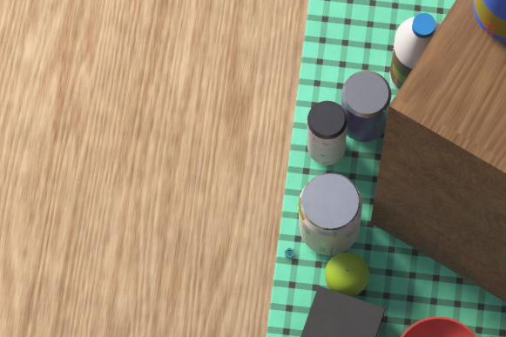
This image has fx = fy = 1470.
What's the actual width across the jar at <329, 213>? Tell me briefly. The jar at <329, 213>: about 0.08 m.
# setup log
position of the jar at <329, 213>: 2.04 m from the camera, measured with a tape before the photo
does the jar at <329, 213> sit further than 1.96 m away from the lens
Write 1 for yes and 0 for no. 1
